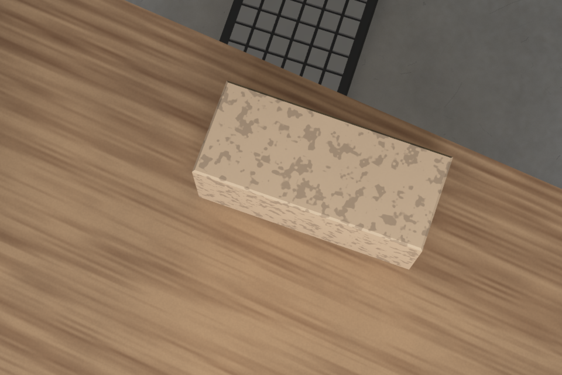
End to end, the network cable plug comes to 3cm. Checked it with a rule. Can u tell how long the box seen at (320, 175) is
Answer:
roughly 8.4cm
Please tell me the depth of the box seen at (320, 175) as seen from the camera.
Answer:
roughly 40cm
